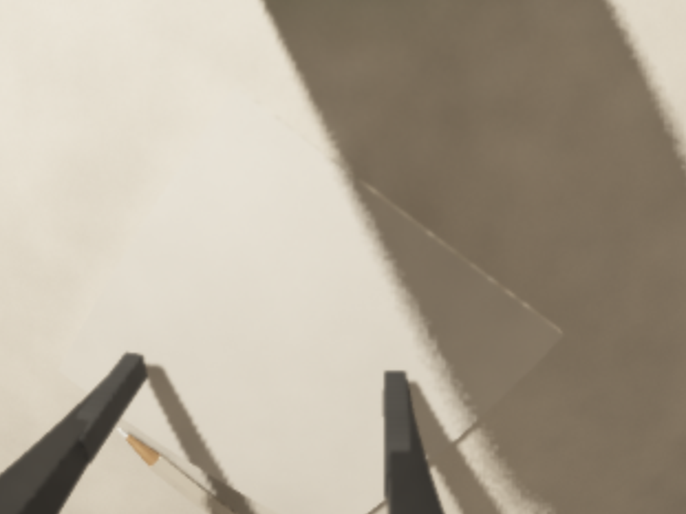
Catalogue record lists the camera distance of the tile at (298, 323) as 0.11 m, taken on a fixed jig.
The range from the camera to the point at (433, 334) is 0.109 m.
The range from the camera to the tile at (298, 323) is 0.11 m.
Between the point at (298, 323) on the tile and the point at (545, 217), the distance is 0.053 m.
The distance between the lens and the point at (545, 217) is 0.102 m.
